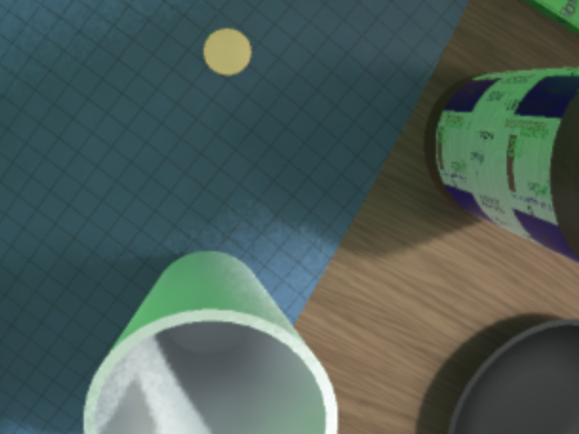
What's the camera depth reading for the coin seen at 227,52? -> That's 254 millimetres.
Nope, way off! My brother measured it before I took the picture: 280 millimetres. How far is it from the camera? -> 280 millimetres from the camera.
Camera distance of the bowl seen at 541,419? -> The camera is 333 millimetres from the bowl seen at 541,419.
